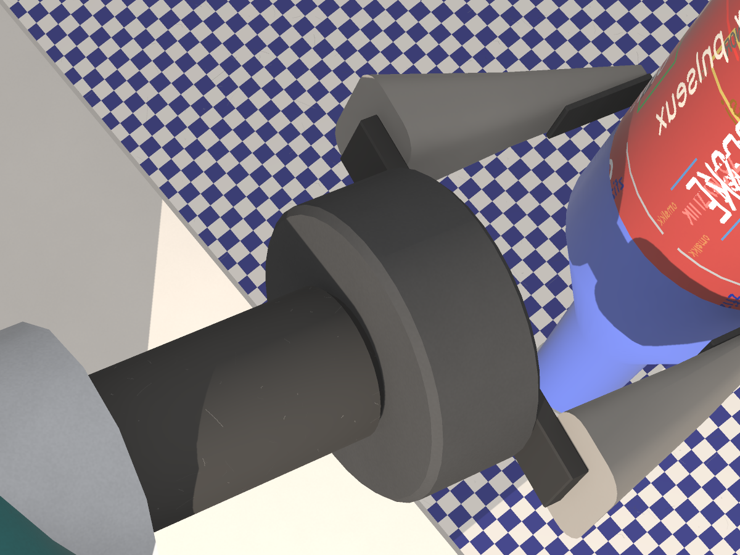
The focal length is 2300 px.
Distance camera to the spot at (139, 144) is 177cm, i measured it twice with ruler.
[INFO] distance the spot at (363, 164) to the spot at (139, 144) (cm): 116
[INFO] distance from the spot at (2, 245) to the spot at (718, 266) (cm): 37
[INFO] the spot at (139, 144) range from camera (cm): 177
